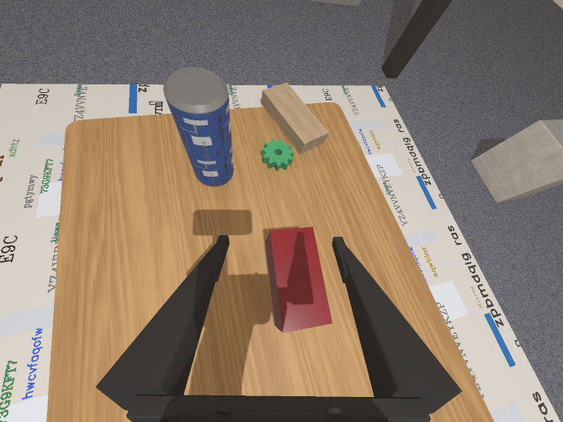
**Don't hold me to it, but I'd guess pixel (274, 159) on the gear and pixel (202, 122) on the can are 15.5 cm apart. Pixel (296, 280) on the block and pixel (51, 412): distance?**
24.4 cm

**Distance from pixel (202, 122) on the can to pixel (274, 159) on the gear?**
13.9 cm

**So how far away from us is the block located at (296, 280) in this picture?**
21.1 cm

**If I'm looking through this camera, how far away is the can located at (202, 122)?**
18.1 cm

